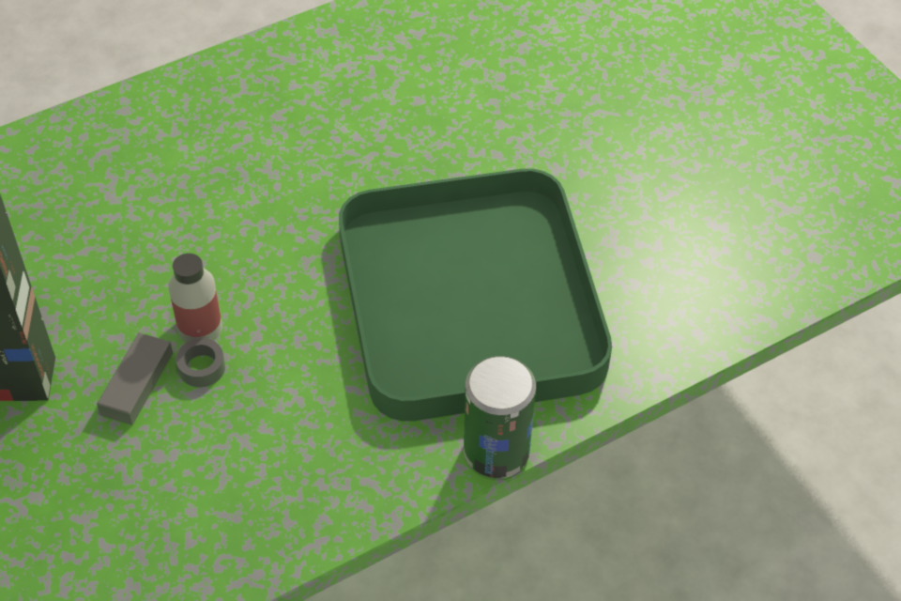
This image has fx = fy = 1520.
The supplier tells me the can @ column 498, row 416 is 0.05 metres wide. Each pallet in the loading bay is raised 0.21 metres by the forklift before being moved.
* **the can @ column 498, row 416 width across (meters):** 0.05
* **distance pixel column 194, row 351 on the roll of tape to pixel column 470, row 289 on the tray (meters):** 0.24
